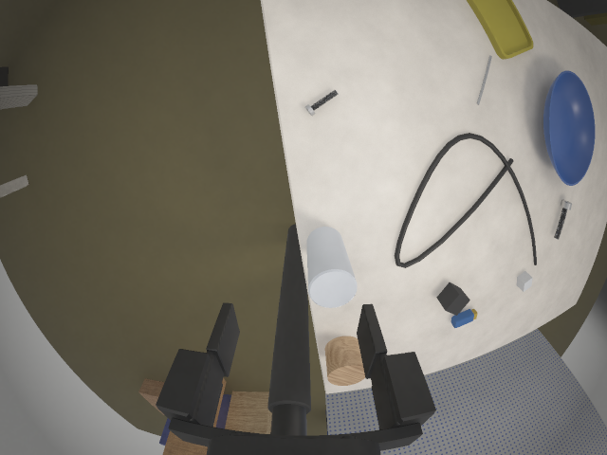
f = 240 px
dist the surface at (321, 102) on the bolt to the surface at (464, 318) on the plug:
366 mm
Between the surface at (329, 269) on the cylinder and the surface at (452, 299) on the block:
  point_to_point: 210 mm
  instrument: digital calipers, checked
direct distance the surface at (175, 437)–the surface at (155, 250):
1459 mm
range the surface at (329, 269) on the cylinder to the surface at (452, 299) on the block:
210 mm
